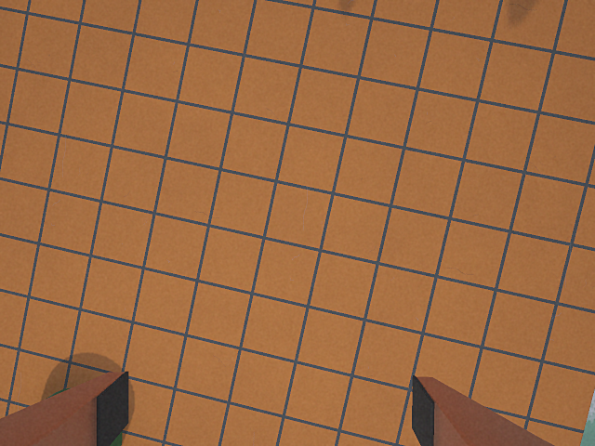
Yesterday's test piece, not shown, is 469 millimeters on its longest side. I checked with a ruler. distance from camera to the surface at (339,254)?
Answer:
248 millimeters
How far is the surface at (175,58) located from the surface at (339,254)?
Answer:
169 millimeters
